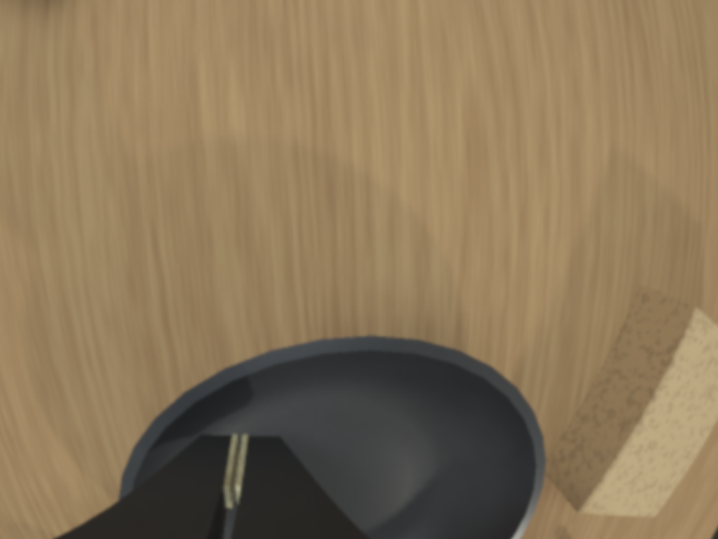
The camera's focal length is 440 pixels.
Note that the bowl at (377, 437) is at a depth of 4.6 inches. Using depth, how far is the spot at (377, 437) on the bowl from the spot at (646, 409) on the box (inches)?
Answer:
3.3
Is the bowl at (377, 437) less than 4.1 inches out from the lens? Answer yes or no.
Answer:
No.
